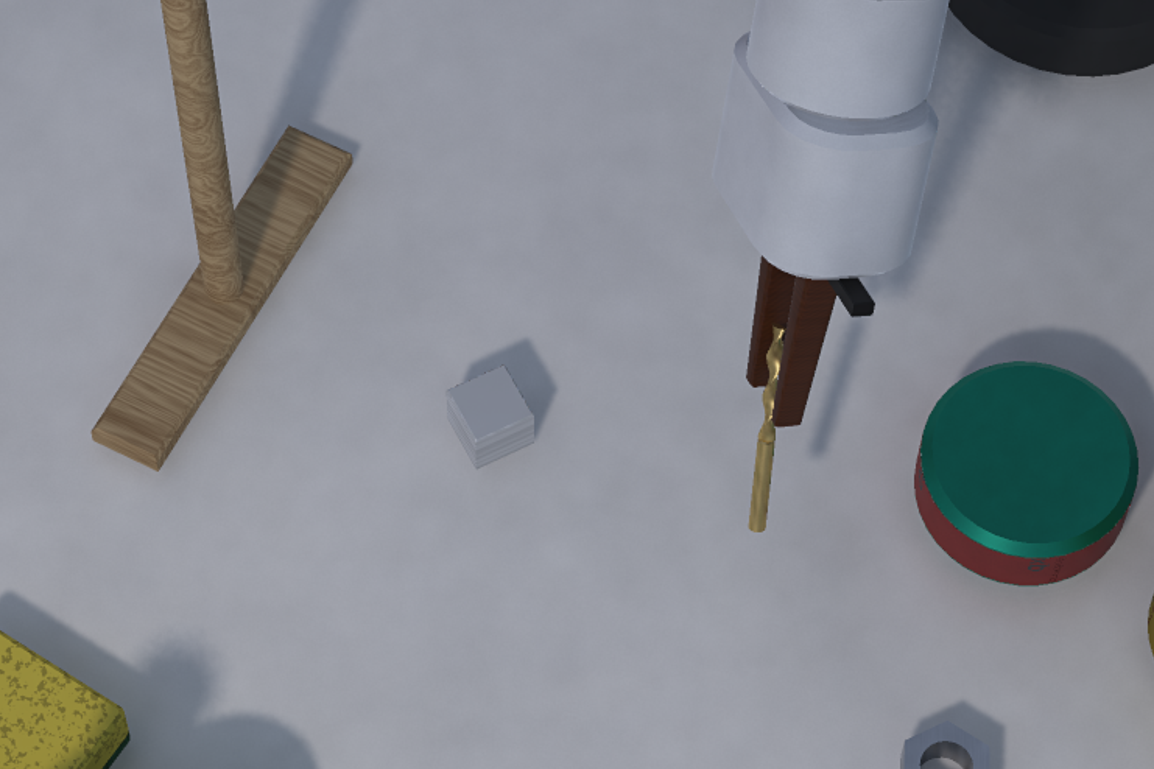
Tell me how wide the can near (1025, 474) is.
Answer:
0.08 metres.
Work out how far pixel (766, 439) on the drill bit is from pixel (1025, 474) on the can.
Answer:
0.12 metres.
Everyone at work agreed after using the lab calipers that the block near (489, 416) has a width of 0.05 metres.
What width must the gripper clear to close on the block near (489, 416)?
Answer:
0.05 metres.
